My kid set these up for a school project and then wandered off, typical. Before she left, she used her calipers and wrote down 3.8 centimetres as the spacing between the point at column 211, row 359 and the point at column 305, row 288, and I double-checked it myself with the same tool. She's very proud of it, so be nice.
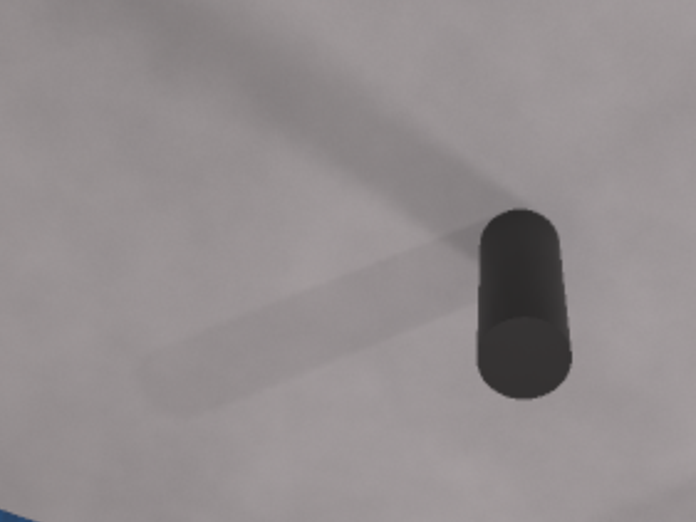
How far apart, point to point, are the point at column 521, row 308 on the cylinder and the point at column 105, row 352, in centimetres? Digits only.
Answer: 14.2
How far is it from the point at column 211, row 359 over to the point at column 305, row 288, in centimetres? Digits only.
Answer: 3.8
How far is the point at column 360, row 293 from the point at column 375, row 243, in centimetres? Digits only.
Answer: 1.6
